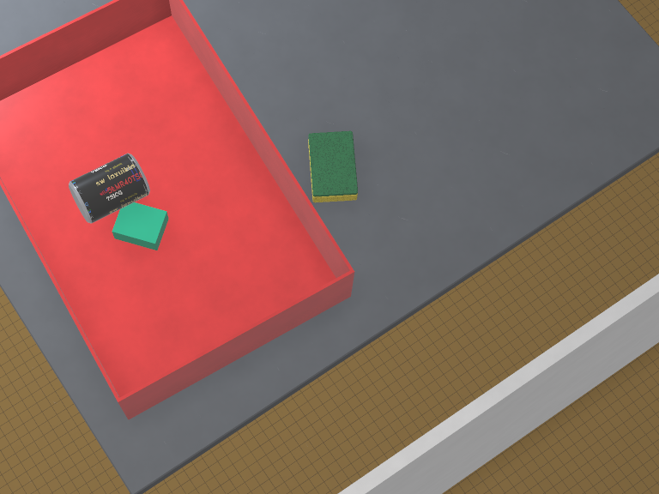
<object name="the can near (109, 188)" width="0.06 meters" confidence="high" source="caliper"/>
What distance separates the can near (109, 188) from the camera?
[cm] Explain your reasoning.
Physical span ≈ 6.0 cm (from the question)
Edges: (99, 167), (120, 209)
Span in the image = sqrt((120 - 99)^2 + (209 - 167)^2) = 47 px
Focal length ≈ 1200 px
Distance from the camera = focal length * physical span / span in the image = 1200 * 6.0 / 47 = 153.2 cm
